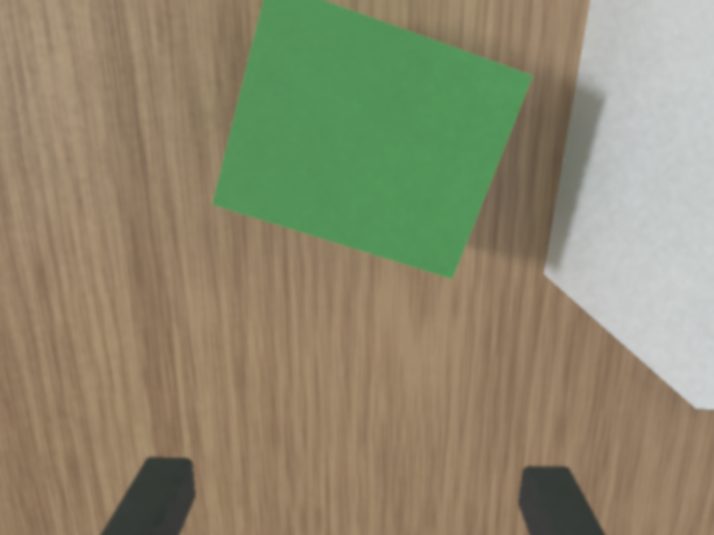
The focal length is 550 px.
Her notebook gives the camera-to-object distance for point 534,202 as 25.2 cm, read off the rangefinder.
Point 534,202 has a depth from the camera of 25.2 cm.
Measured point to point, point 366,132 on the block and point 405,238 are 3.9 cm apart.
